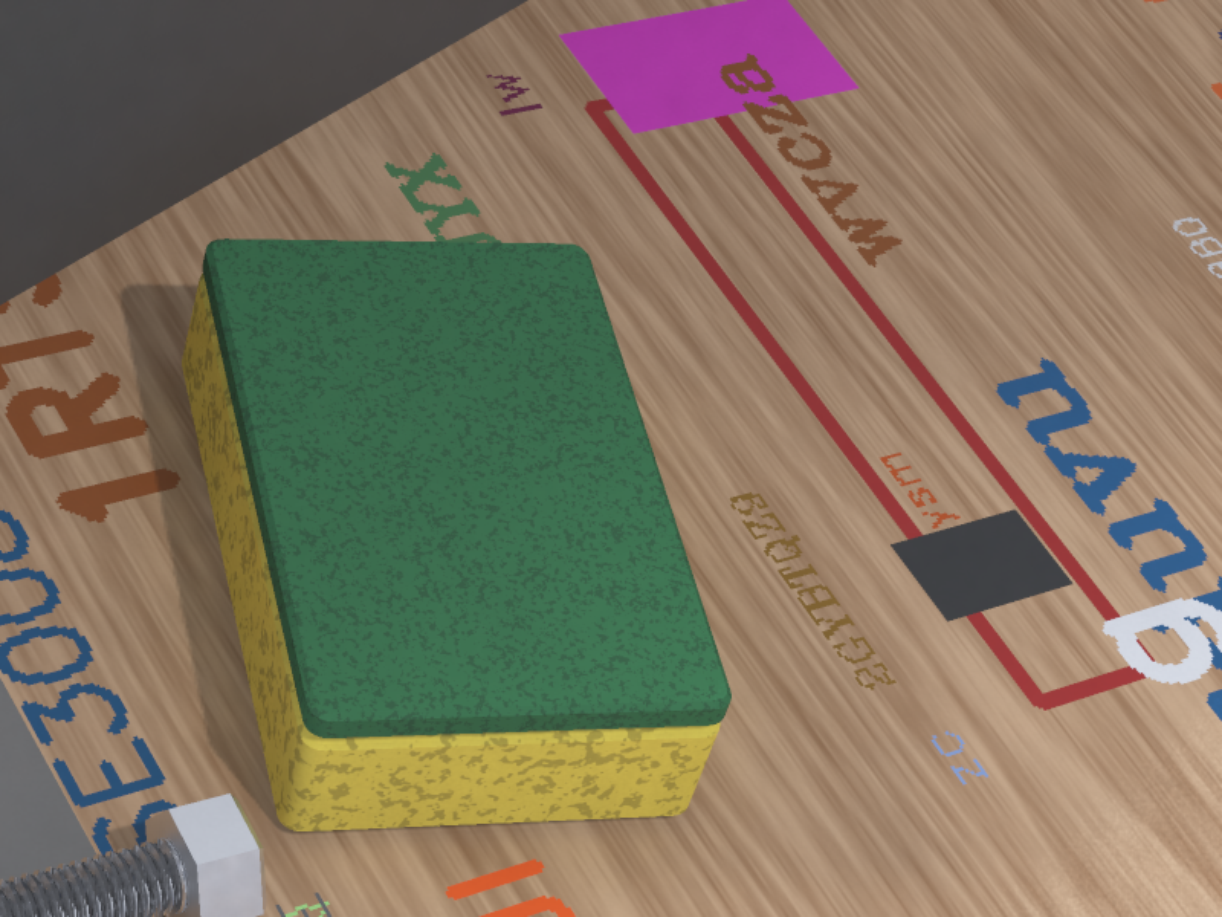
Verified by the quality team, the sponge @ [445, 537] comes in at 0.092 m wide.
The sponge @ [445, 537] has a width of 0.092 m.
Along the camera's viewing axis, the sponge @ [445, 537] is 0.71 m out.
